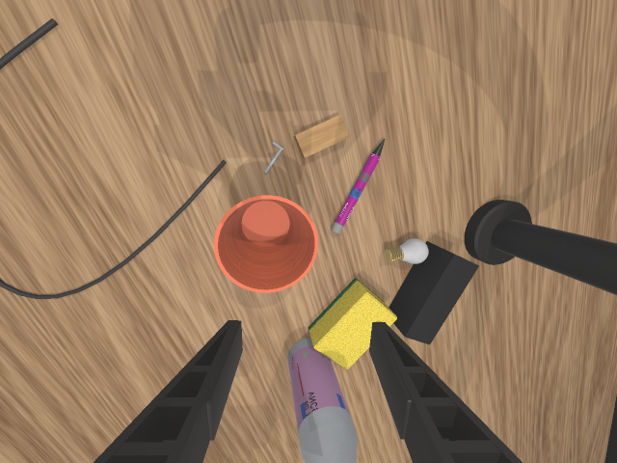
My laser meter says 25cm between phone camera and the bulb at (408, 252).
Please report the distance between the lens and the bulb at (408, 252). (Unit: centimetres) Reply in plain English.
The answer is 25cm.

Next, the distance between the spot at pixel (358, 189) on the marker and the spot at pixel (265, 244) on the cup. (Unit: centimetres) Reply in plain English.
I get 10.5cm.

